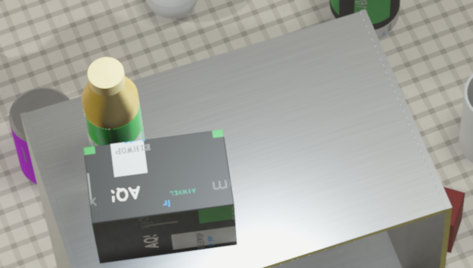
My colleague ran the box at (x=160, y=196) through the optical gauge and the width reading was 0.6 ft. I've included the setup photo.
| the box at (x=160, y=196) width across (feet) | 0.6 |
